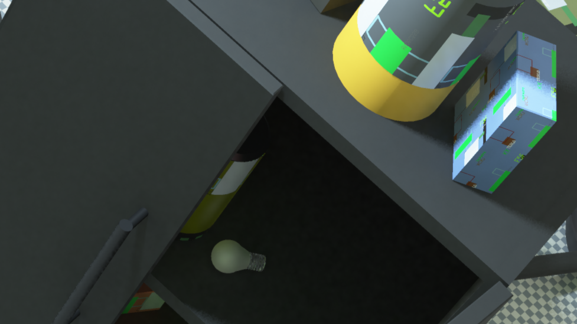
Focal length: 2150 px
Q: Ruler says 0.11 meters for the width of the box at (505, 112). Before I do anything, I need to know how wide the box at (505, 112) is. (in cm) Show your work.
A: Actual span = 11.0 cm (as stated)
No estimate is needed, so the answer is 11.0 cm.
